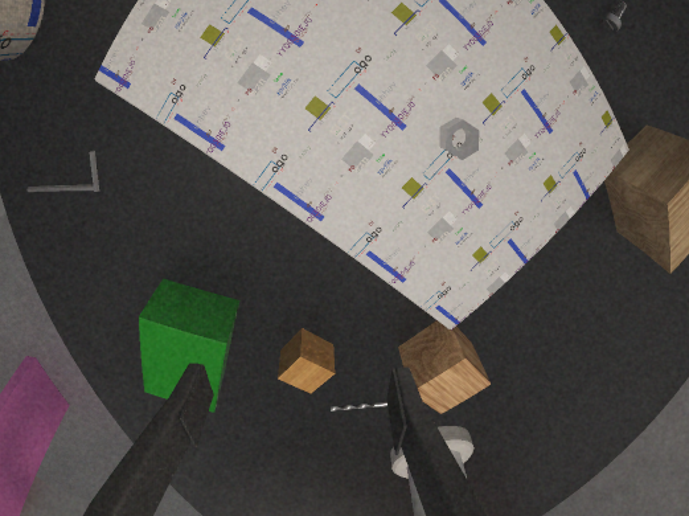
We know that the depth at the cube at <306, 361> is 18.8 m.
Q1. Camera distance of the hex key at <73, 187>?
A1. 14.3 cm

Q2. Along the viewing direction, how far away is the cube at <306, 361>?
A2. That 18.8 m doesn't fit this picture. I'd estimate 18.8 cm.

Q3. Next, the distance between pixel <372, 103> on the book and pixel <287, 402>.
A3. 22.6 cm

